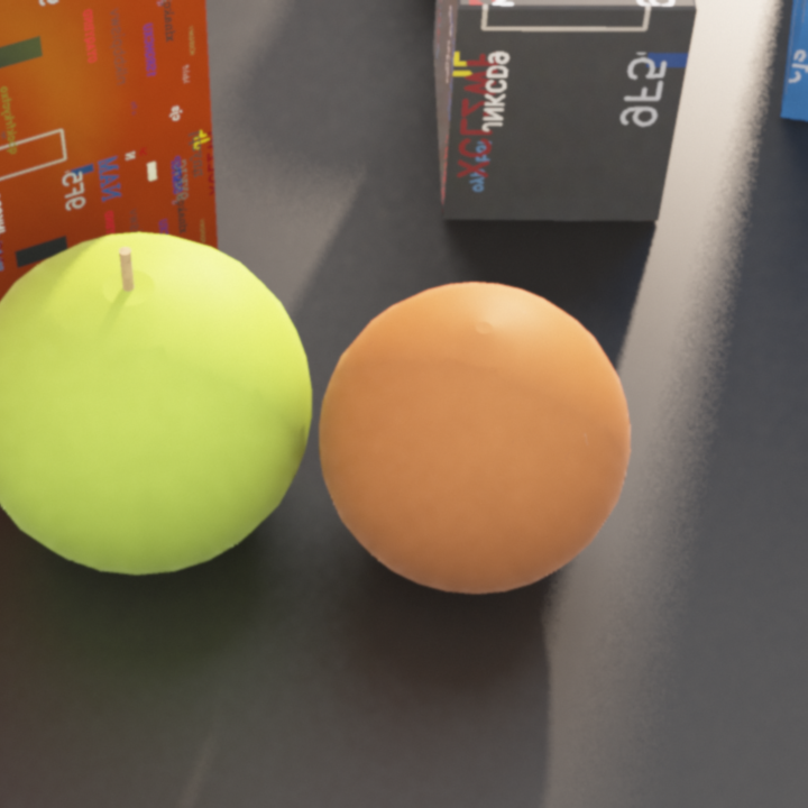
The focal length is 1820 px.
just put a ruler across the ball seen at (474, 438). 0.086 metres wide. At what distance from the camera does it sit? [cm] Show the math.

Actual span = 8.6 cm (from the question)
Opposite edges: (319, 438), (630, 438)
Span in pixels = 630 - 319 = 311 px
Depth = focal length * actual span / span in pixels = 1820 * 8.6 / 311 = 50.3 cm
